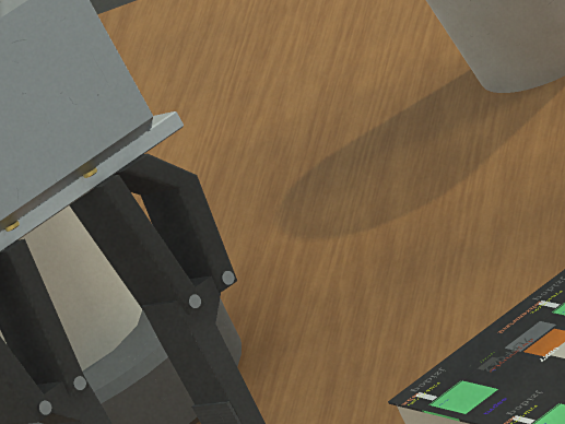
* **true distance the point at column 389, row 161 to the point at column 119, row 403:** 22 centimeters
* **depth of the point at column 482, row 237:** 203 centimeters
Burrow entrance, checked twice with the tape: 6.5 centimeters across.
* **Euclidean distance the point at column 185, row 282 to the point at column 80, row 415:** 6 centimeters
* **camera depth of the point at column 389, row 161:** 213 centimeters
